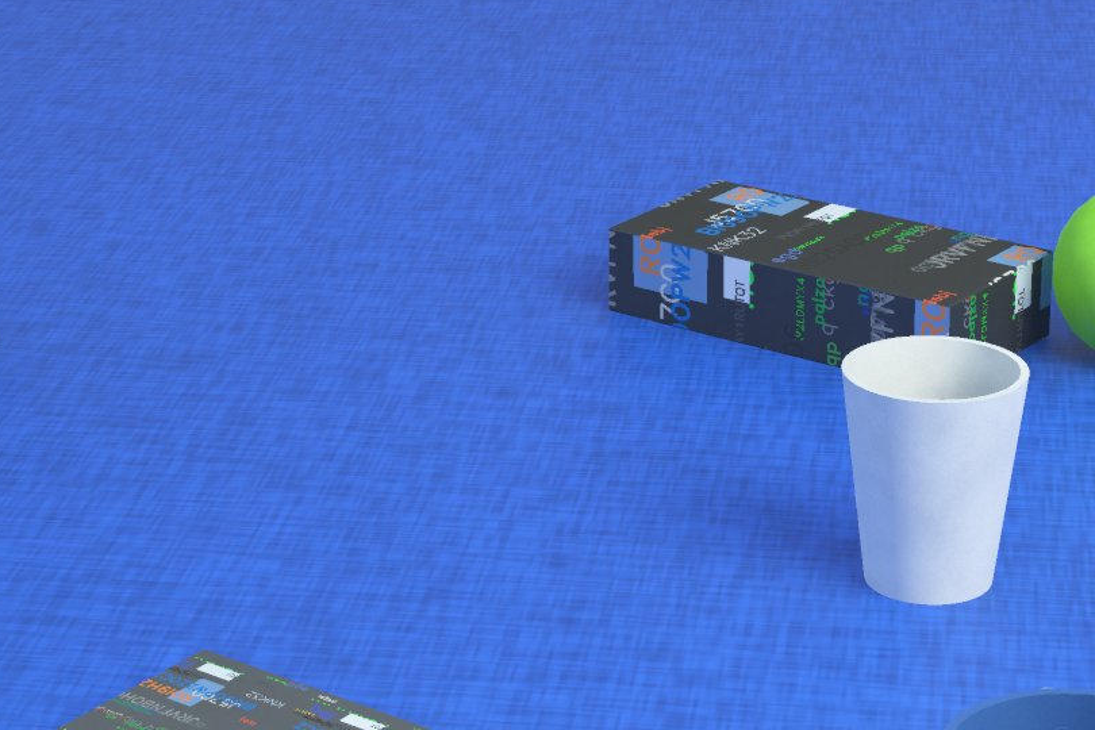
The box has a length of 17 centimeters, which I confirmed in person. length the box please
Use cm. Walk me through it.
Physical span = 17.0 cm, as given
No estimate is needed, so the answer is 17.0 cm.
